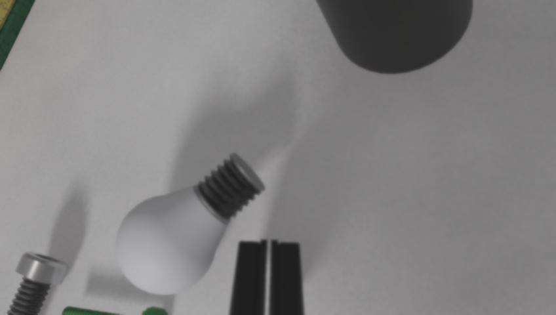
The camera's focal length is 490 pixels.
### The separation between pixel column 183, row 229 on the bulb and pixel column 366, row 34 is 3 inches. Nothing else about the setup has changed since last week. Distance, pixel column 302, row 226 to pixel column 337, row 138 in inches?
1.2 inches

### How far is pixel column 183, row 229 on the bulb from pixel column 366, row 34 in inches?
3 inches

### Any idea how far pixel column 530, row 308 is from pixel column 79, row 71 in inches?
7.6 inches

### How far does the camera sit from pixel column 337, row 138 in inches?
6.3 inches

